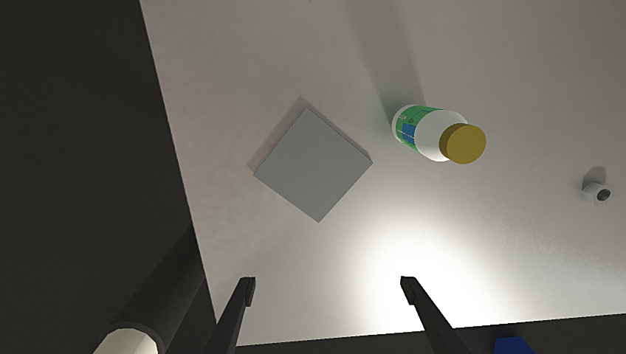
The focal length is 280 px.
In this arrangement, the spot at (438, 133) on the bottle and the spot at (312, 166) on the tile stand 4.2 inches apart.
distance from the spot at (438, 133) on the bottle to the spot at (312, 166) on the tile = 4.2 inches
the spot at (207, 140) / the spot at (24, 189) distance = 45.4 inches
